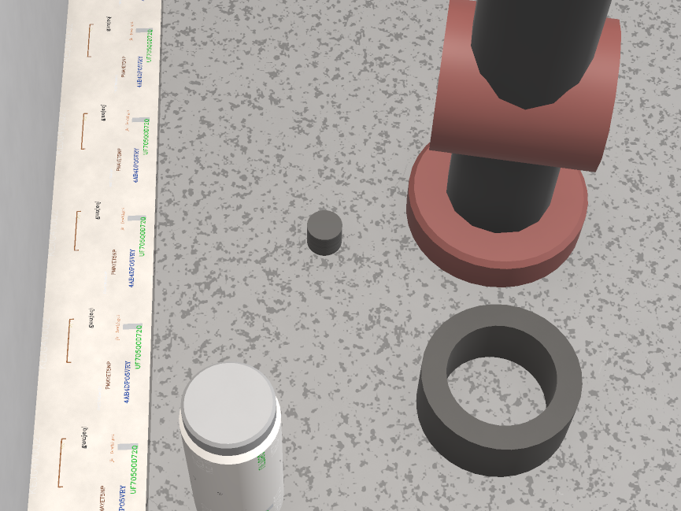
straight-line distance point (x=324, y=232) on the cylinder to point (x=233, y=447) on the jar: 266 millimetres.
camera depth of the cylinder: 978 millimetres.
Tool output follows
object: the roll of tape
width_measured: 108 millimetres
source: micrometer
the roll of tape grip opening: 108 millimetres.
